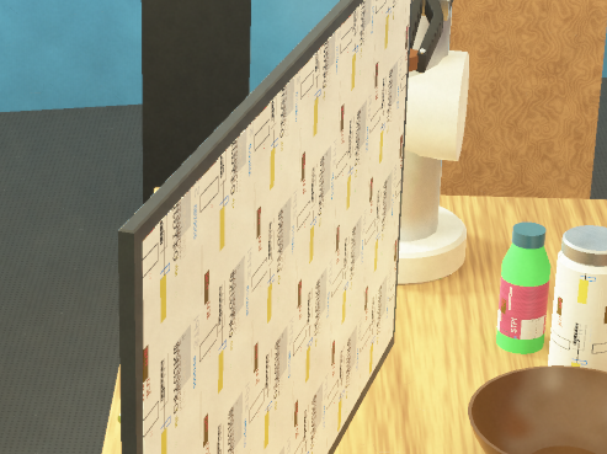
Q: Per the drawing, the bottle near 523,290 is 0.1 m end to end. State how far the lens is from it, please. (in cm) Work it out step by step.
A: Actual span = 10.0 cm, as given
Opposite edges: (519, 353), (529, 223)
Span in pixels = √((529 − 519)² + (353 − 223)²) = 130 px
Focal length ≈ 1830 px
Depth = focal length × actual span / span in pixels = 1830 × 10.0 / 130 = 140.8 cm
